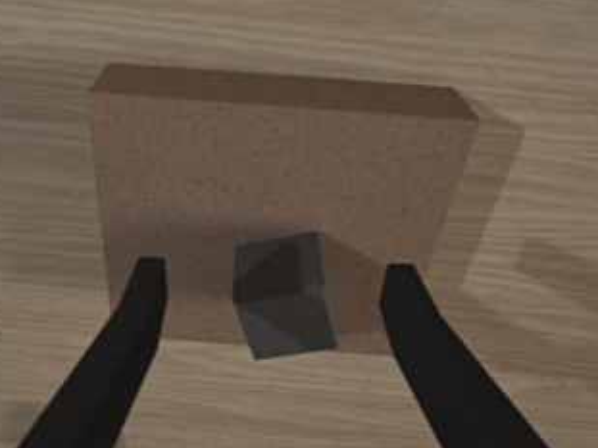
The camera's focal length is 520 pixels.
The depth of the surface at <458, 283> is 0.289 metres.
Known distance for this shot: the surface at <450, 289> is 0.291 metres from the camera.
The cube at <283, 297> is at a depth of 0.191 metres.
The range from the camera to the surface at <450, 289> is 0.291 metres.
